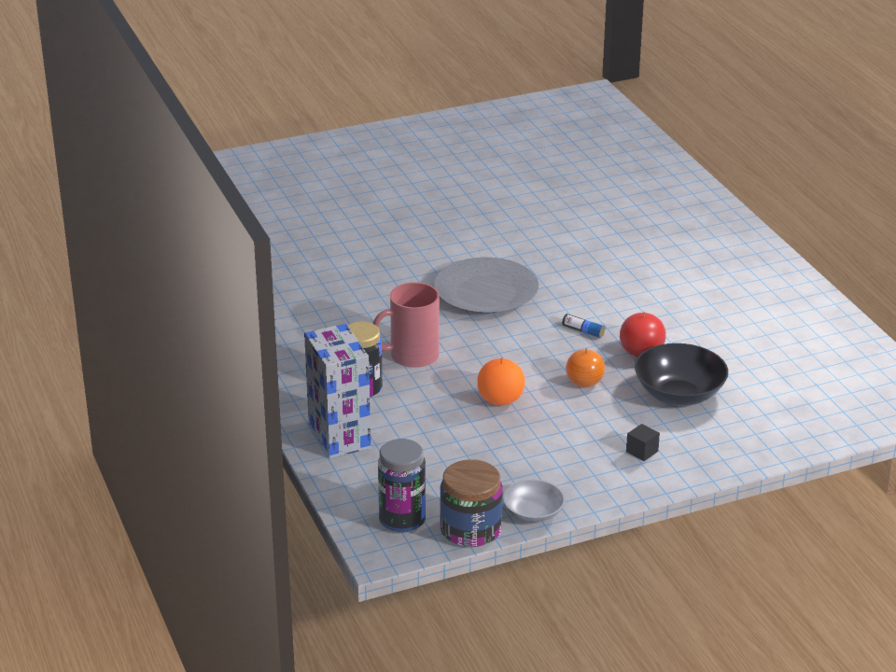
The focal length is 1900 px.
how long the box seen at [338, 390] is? roughly 0.19 m
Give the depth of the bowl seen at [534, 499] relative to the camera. roughly 2.77 m
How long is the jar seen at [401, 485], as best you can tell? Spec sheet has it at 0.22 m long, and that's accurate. 0.22 m
